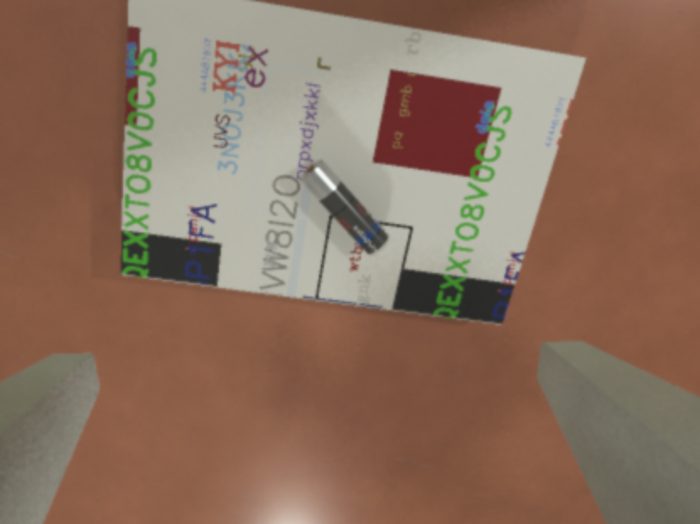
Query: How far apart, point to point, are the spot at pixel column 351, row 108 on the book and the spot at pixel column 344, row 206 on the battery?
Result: Looks like 4.5 centimetres.
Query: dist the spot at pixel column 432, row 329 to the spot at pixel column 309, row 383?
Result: My estimate is 8 centimetres.
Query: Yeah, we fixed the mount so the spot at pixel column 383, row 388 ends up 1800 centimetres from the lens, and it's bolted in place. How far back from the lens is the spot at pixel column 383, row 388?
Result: 1800 centimetres can't be right. It looks like about 34.5 centimetres.
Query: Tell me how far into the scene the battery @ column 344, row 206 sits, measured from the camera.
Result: About 26.2 centimetres from the camera.
